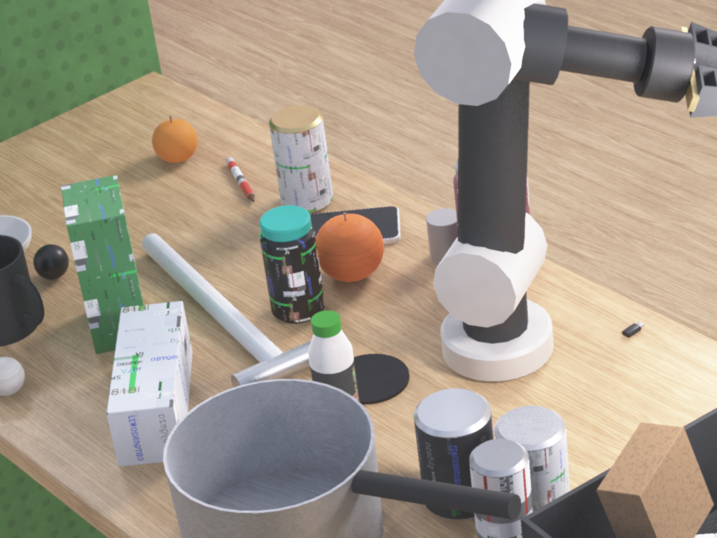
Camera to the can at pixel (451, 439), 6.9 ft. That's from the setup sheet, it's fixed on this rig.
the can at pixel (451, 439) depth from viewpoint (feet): 6.9
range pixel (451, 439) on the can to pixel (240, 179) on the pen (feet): 2.9
